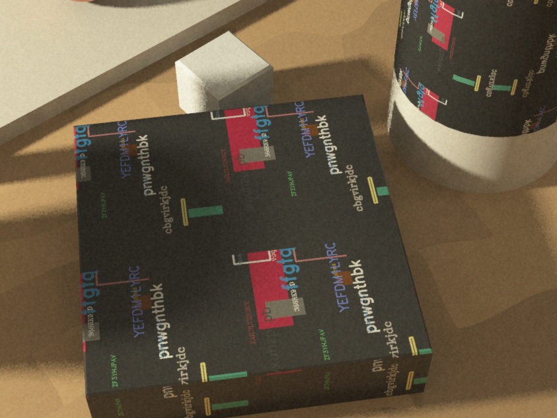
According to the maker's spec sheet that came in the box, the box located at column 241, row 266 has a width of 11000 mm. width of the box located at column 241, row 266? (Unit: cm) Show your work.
11000 mm can't be right, so I'll go by the picture.
Depth ~ 44.5 cm
Endpoints: (80, 280), (401, 239)
Apparent span = sqrt((401 - 80)**2 + (280 - 239)**2) = 324 px
Focal length ~ 1060 px
Real span = depth * apparent span / focal length = 44.5 * 324 / 1060 = 13.6 cm
